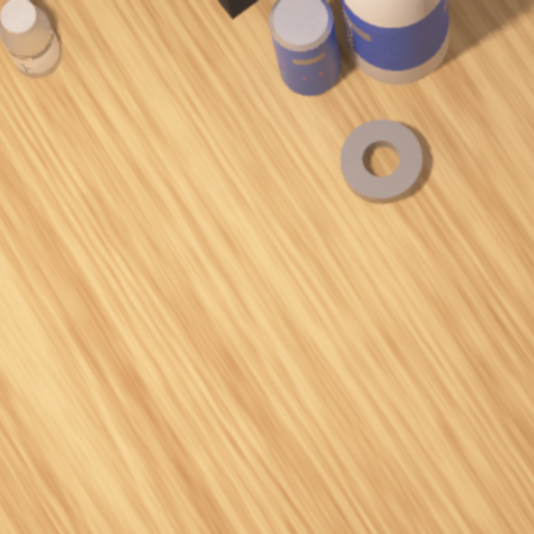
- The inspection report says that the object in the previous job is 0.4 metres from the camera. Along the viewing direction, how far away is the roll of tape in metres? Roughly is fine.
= 2.5
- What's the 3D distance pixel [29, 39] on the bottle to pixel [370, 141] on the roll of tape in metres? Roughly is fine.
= 0.3
